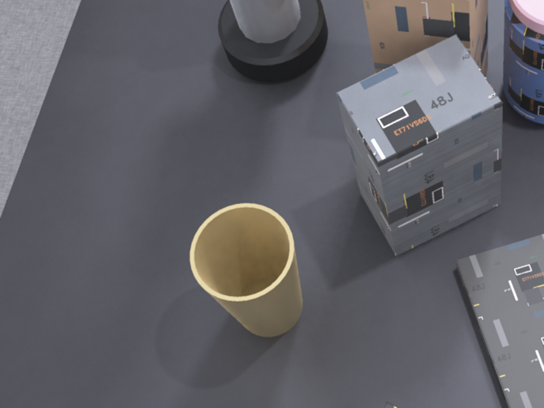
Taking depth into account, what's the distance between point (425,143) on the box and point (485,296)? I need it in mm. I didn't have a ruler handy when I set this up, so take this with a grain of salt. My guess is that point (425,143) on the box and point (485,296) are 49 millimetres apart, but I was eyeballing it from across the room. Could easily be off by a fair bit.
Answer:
Straight line: 151 millimetres.
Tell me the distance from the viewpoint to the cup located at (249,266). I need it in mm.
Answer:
Roughly 811 millimetres from the viewpoint.
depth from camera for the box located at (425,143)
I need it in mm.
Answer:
Around 689 millimetres.
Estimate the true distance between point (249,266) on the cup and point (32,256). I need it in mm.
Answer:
Approximately 198 millimetres.
